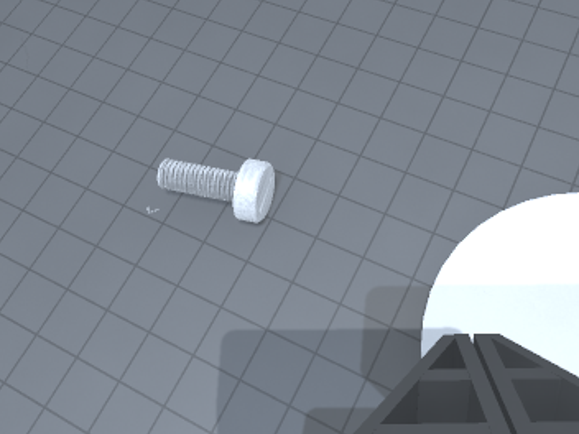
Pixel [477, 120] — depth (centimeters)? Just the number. 20.8
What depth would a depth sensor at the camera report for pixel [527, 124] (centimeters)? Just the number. 20.5
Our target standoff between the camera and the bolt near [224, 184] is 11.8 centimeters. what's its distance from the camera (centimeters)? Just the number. 19.7
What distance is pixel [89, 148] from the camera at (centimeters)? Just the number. 22.7
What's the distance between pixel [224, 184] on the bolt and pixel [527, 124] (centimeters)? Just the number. 9.9
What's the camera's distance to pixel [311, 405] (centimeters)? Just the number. 17.8
